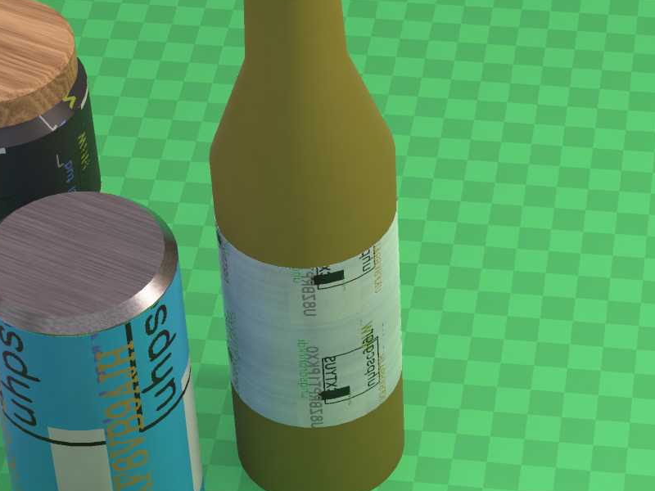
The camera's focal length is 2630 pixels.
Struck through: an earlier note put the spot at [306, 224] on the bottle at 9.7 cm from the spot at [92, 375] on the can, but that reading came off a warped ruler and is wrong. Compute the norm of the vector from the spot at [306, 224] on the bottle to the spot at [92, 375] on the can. 8.3 cm or so.
